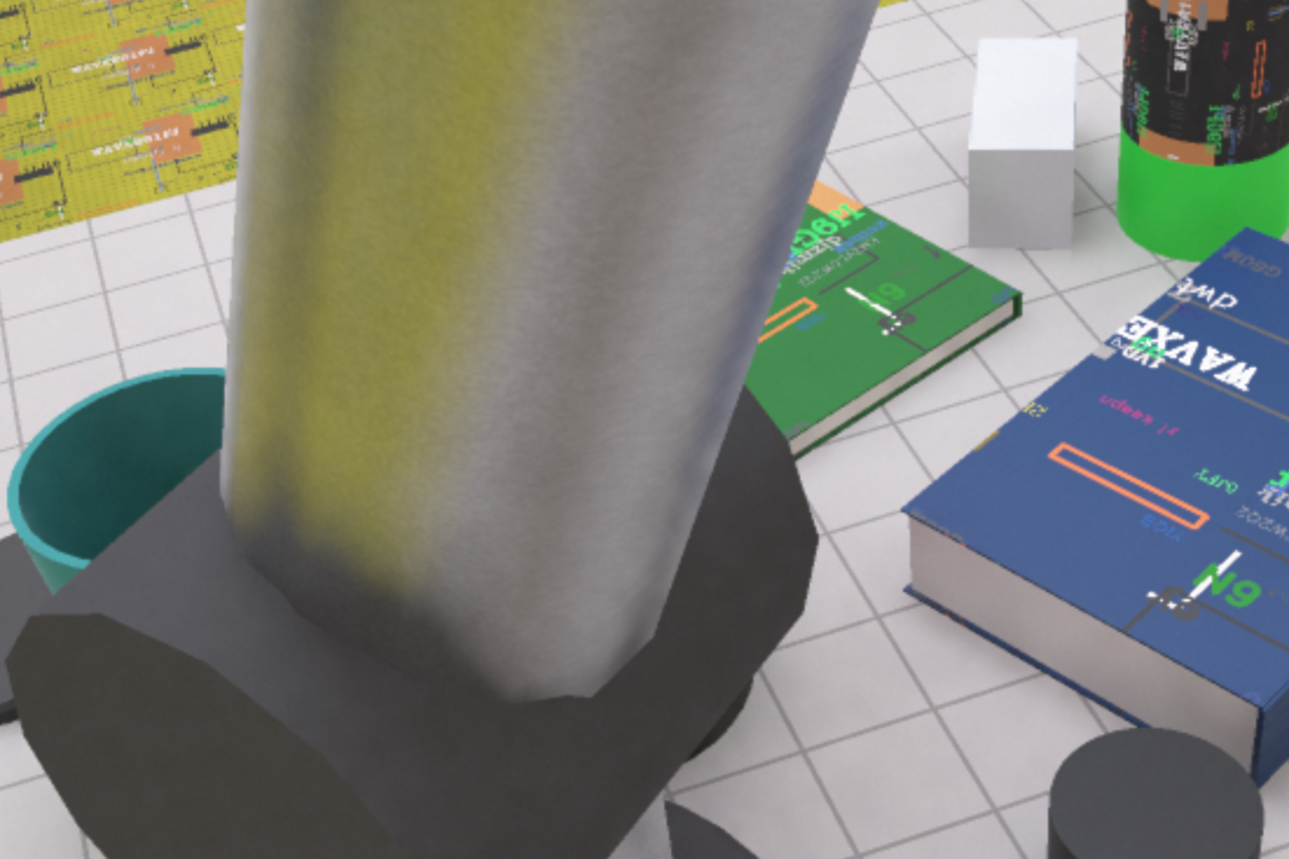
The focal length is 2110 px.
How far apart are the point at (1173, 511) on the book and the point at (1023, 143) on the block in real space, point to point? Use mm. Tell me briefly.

Estimated: 180mm.

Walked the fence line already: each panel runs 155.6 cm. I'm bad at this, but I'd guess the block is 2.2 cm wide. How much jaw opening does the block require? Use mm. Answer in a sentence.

I'd estimate 36mm.

